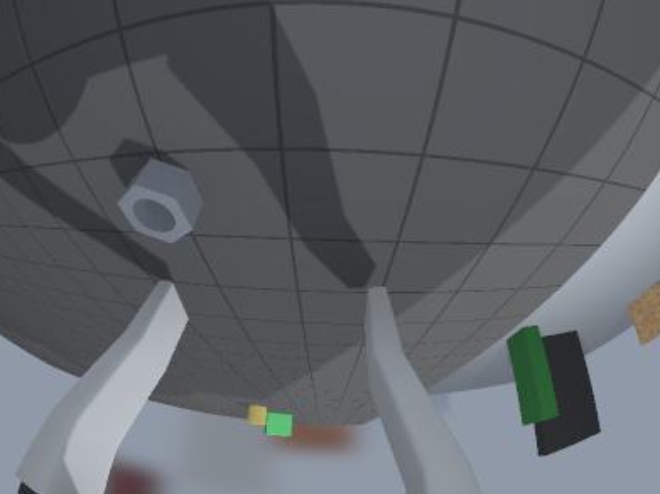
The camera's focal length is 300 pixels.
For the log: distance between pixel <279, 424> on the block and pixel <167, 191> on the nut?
About 58.2 cm
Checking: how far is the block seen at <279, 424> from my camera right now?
About 51.9 cm
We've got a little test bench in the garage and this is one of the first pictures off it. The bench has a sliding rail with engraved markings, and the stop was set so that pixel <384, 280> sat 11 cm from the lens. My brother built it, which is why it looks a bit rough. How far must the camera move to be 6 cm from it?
5 cm
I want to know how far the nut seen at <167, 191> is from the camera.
About 6.4 cm
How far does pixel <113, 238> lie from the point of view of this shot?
About 9.4 cm
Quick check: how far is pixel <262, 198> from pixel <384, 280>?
About 5.5 cm
